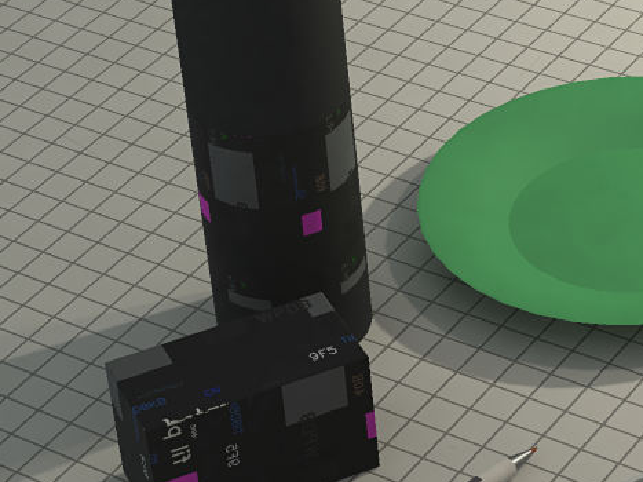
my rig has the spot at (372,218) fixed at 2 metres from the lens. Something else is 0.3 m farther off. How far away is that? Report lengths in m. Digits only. 2.3
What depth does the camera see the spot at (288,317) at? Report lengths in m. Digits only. 1.76
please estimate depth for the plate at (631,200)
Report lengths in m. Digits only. 1.98
